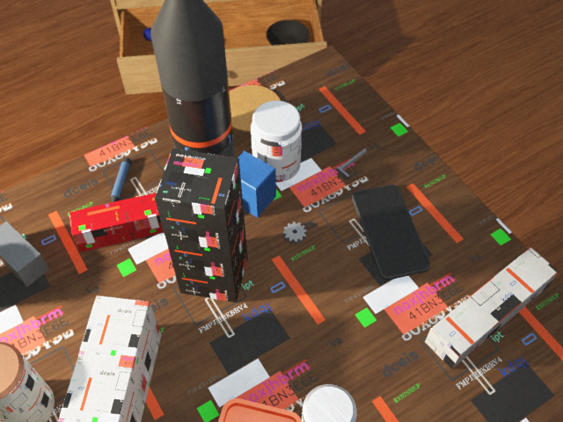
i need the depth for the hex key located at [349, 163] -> roughly 39.3 inches
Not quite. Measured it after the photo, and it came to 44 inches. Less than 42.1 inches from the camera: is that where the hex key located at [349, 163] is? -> no
